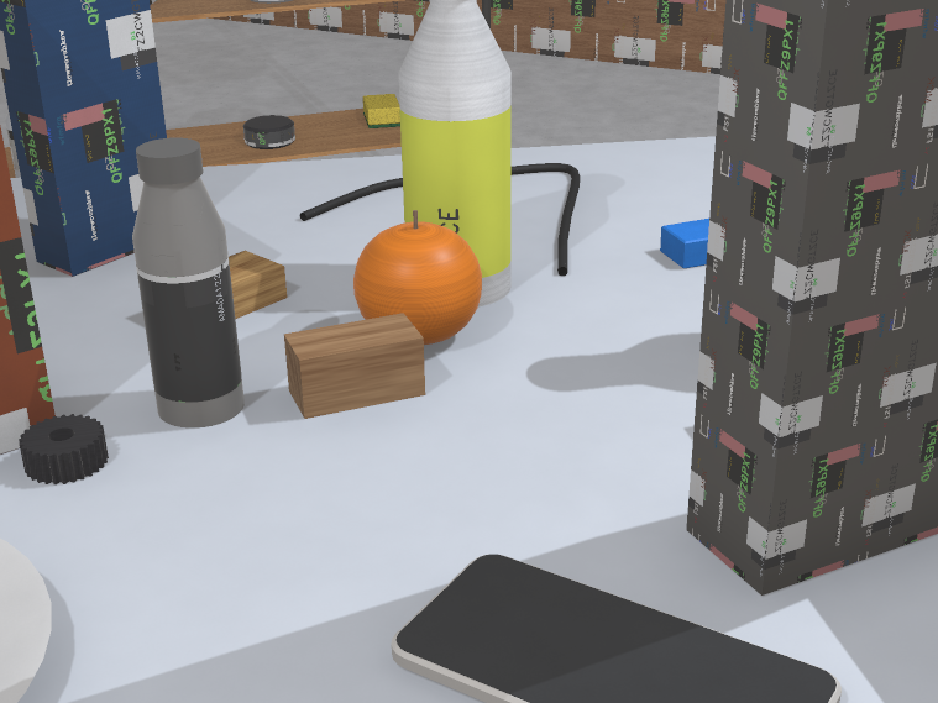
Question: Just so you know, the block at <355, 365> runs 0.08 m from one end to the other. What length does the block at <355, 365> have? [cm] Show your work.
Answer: Actual size = 8.0 cm, as given
No estimate is needed, so the answer is 8.0 cm.
